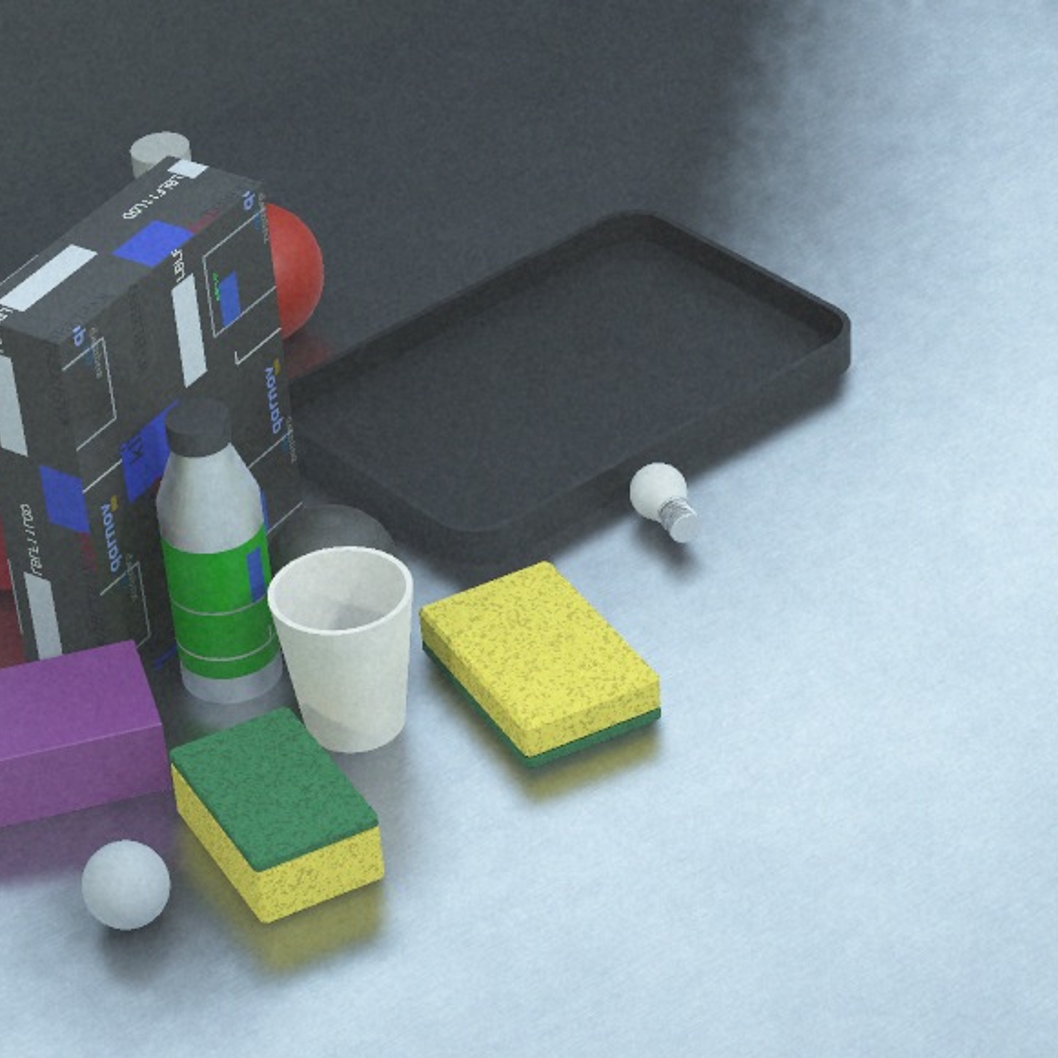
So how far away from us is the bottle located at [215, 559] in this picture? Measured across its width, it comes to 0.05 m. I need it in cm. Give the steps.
True span = 5.0 cm (given)
Edges: (165, 557), (266, 543)
Span in pixels = sqrt((266 - 165)^2 + (557 - 543)^2) = 102 px
Focal length: about 3880 px
Distance from the camera = focal length * true span / span in pixels = 3880 * 5.0 / 102 = 190.2 cm
